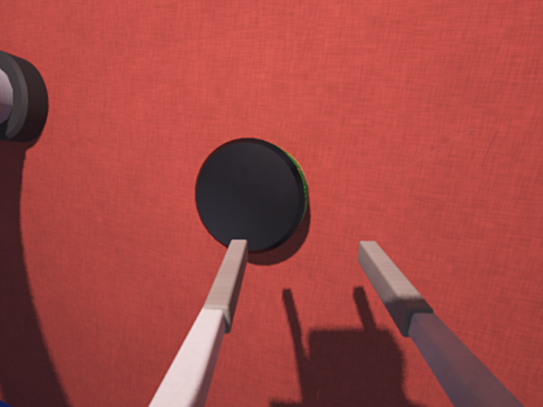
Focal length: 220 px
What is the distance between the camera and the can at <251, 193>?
15.6 centimetres
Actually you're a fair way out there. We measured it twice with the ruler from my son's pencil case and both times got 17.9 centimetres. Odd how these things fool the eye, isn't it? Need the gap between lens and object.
17.9 centimetres
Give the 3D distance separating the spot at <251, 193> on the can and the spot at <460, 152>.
16.9 centimetres
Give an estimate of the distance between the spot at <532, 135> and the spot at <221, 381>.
37 centimetres
